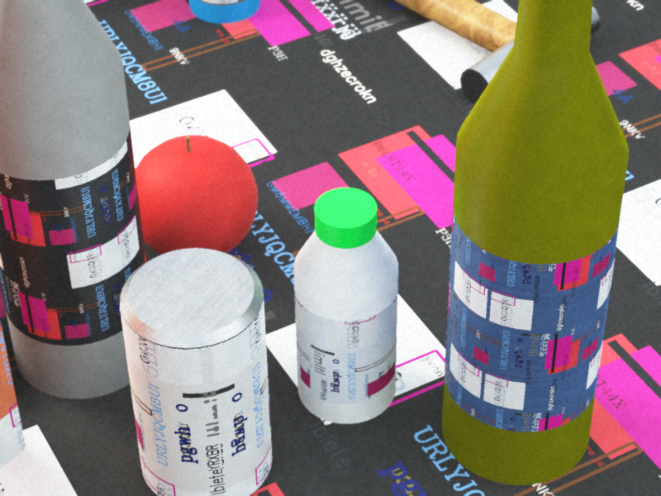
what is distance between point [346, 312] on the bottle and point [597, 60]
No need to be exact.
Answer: About 0.37 m.
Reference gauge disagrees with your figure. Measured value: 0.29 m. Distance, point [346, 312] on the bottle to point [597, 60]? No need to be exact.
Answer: The stated value is 0.29 m.
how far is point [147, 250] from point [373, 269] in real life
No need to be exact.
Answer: Straight line: 0.16 m.
